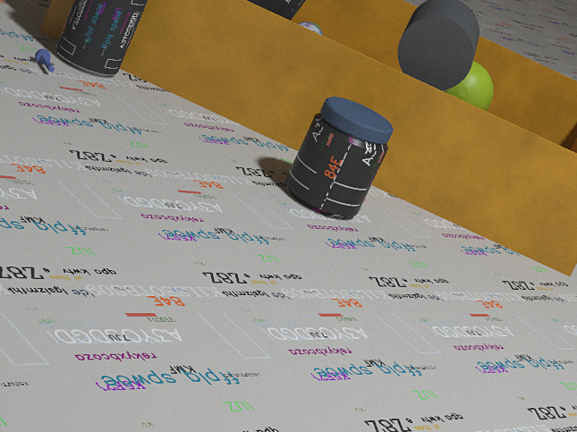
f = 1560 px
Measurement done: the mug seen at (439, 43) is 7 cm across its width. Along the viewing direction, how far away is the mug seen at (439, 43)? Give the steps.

True size ≈ 7.0 cm, as given
Edges: (407, 25), (473, 56)
Size in the image = sqrt((473 - 407)^2 + (56 - 25)^2) = 73 px
Depth = focal length * true size / size in the image = 1560 * 7.0 / 73 = 149.6 cm
